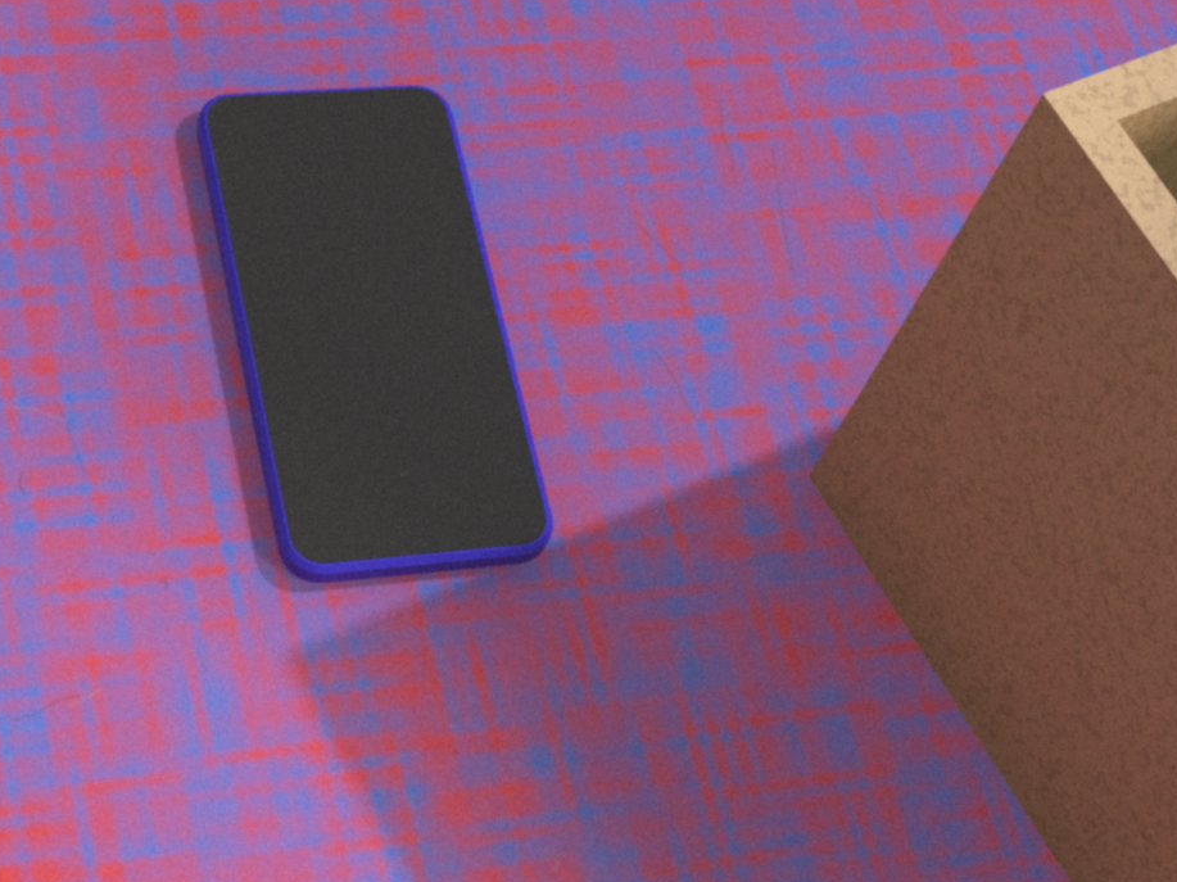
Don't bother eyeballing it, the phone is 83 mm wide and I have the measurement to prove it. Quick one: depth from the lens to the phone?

approximately 898 mm

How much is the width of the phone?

83 mm

